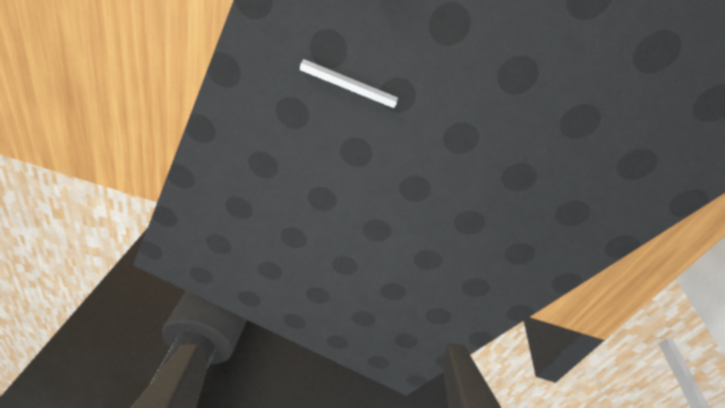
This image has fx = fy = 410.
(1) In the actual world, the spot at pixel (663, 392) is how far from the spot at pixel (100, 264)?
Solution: 2819mm
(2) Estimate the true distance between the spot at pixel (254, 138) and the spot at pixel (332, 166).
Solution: 69mm
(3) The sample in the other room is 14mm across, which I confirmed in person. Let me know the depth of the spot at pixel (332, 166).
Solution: 348mm
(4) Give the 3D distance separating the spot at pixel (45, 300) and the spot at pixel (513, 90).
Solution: 2777mm
